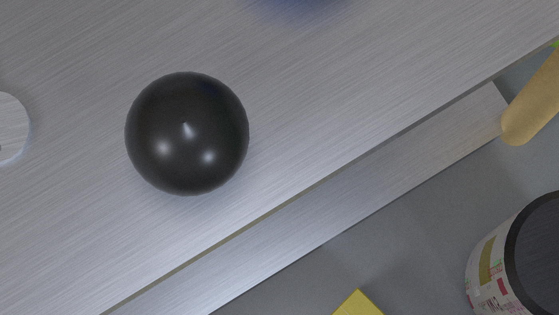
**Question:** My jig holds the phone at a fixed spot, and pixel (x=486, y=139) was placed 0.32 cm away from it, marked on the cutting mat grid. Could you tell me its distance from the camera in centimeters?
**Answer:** I think there's been a mix-up: it looks like 68.1 cm, not 0.32 cm.

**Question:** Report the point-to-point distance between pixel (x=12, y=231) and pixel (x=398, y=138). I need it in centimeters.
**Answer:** 30.4 cm

